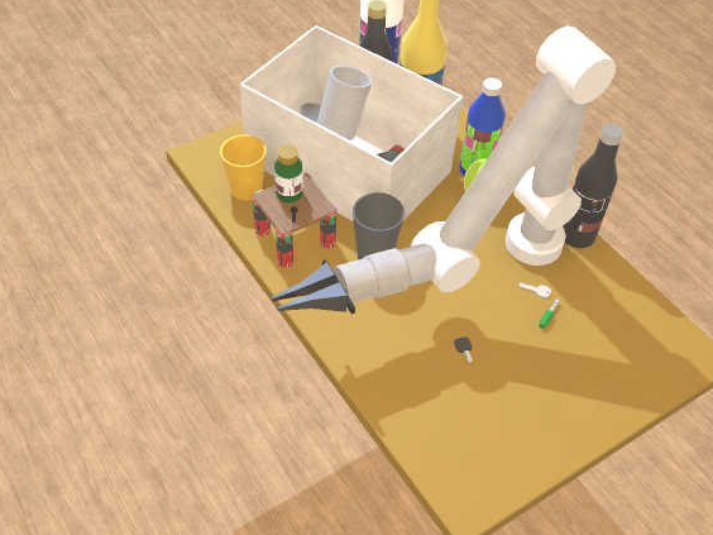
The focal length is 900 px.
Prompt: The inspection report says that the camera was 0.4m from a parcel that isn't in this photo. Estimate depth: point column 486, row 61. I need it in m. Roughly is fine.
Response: 3.1m

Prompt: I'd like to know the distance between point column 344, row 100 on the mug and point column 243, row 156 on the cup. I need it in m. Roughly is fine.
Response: 0.2m

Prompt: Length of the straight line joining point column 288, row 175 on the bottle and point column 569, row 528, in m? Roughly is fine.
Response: 1.1m

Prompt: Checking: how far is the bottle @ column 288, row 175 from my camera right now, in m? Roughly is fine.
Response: 1.4m

